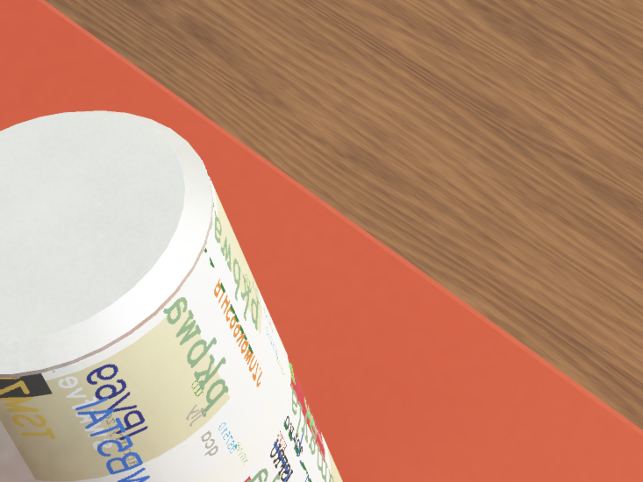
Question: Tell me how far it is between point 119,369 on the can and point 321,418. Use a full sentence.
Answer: From point 119,369 on the can to point 321,418 it is 0.132 m.

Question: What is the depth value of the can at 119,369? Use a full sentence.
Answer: The distance between the lens and the can at 119,369 is 0.432 m.

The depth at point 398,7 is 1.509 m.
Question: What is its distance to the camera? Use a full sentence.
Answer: The depth of point 398,7 is 1.509 m.

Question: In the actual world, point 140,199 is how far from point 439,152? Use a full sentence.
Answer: The 3D distance between point 140,199 and point 439,152 comes to 0.997 m.

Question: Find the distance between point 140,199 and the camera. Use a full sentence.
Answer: Point 140,199 sits 0.423 m from the camera.

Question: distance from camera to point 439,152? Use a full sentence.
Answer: Along the camera's viewing axis, point 439,152 is 1.414 m out.

